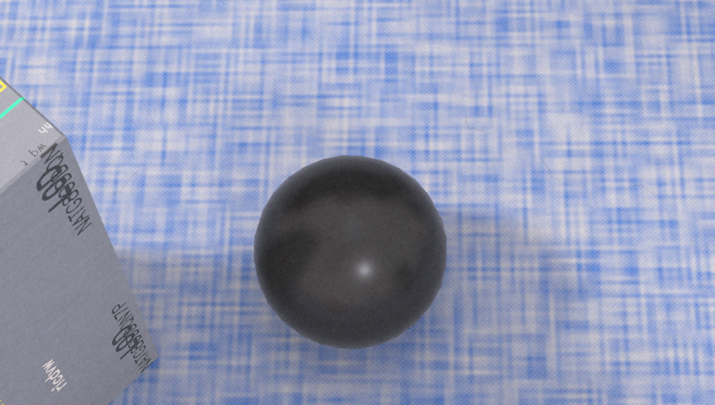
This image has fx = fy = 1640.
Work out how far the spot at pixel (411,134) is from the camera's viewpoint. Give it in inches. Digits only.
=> 24.5
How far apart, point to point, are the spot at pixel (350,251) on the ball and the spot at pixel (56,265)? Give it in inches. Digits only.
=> 4
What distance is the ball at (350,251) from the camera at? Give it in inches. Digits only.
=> 20.9
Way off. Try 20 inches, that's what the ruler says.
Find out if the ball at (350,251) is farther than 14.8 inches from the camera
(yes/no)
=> Yes
